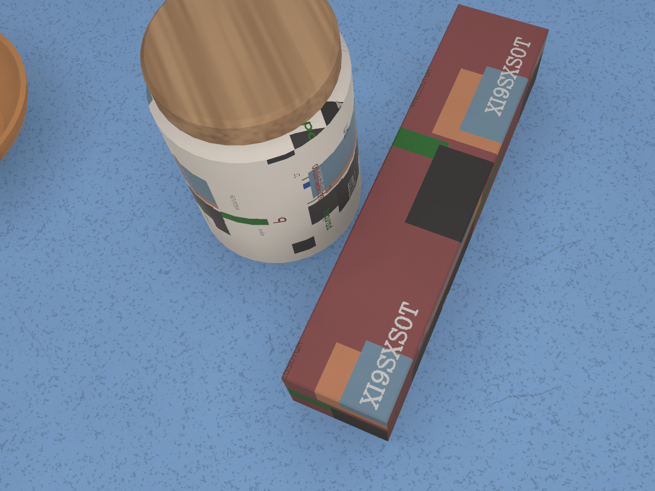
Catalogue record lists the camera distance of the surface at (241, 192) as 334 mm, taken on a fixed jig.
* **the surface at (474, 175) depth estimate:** 372 mm.
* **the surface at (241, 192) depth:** 334 mm.
